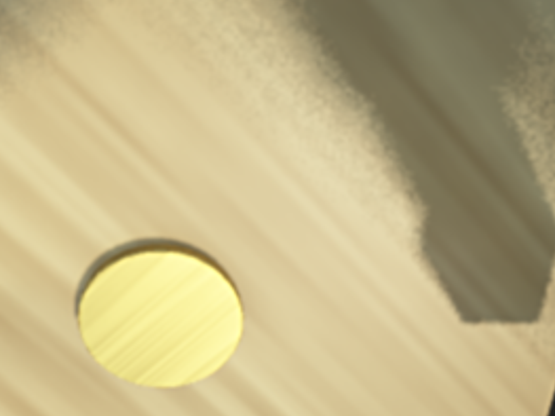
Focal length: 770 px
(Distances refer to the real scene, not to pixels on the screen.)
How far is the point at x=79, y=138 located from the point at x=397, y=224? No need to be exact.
4cm
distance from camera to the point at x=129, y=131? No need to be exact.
9cm
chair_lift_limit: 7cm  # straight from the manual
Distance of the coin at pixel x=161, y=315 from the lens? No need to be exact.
10cm
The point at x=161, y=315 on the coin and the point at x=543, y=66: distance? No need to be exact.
5cm
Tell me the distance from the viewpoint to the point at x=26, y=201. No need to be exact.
9cm
